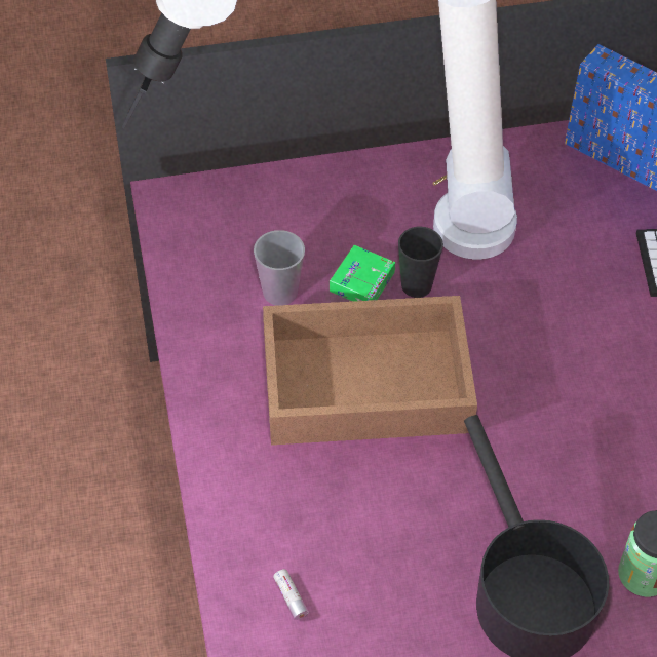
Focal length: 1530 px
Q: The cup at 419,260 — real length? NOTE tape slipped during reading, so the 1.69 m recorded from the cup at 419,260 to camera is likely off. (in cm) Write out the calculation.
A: Depth ≈ 238.1 cm
Edges: (420, 227), (420, 297)
Apparent size = 297 - 227 = 70 px
Actual size = depth · apparent size / focal length = 238.1 · 70 / 1530 = 10.9 cm
